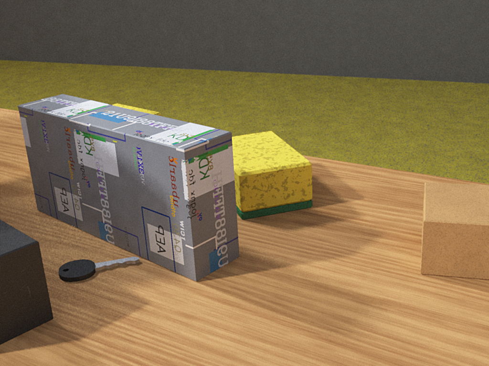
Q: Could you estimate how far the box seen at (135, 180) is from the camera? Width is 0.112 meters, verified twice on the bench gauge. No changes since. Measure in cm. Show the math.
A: True size = 11.2 cm (given)
Endpoints: (114, 244), (144, 112)
Apparent size = sqrt((144 - 114)^2 + (244 - 112)^2) = 135 px
Focal length ≈ 640 px
Distance = focal length * true size / apparent size = 640 * 11.2 / 135 = 53.1 cm
